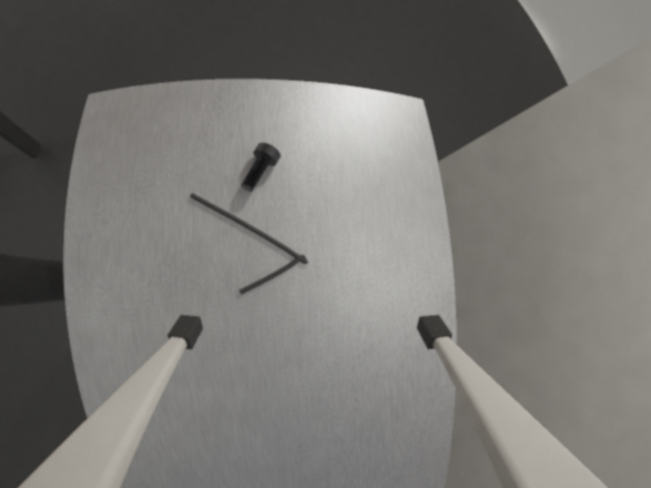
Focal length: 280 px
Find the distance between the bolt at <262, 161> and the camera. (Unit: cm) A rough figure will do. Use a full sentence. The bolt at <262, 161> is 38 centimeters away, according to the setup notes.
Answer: The distance between the lens and the bolt at <262, 161> is 38 centimeters.
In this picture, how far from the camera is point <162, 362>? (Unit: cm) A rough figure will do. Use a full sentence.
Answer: The z-distance from the camera to point <162, 362> is 11 centimeters.
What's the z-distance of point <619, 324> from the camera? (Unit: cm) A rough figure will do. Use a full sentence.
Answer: Point <619, 324> has a depth from the camera of 34 centimeters.
